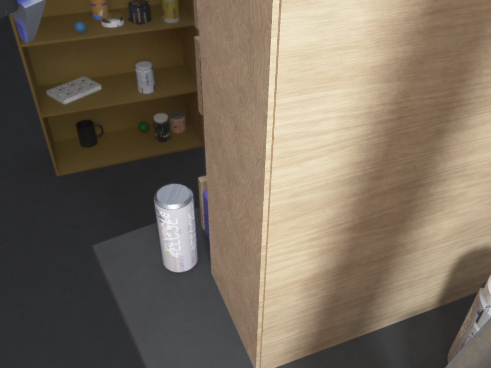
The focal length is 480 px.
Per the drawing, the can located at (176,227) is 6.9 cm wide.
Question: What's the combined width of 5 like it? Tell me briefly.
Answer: It works out to 34.5 cm.

